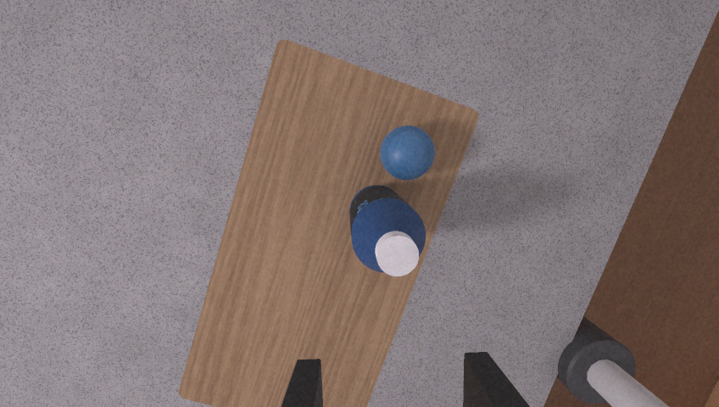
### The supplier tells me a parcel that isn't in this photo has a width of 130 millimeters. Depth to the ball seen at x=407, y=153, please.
~320 millimeters

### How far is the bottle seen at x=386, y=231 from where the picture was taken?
~249 millimeters

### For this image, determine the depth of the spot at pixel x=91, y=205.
~370 millimeters

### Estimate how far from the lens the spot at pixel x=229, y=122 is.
~361 millimeters

